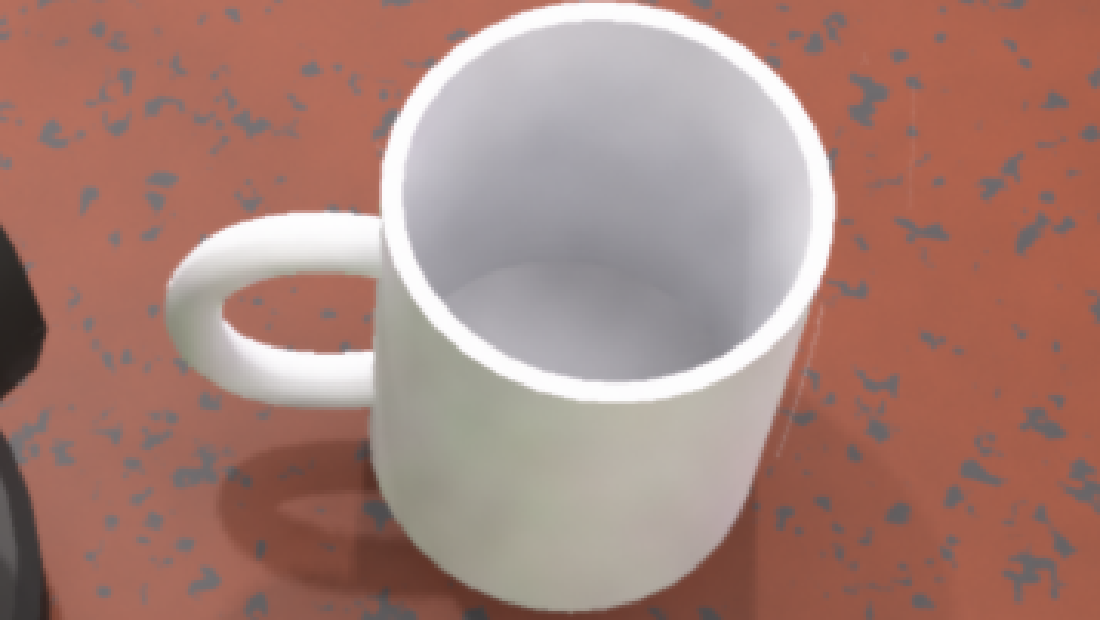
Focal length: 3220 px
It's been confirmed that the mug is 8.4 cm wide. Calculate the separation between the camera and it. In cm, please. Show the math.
Real size = 8.4 cm (as stated)
Opposite edges: (390, 146), (763, 445)
Size in the image = sqrt((763 - 390)**2 + (445 - 146)**2) = 478 px
Depth = focal length * real size / size in the image = 3220 * 8.4 / 478 = 56.6 cm
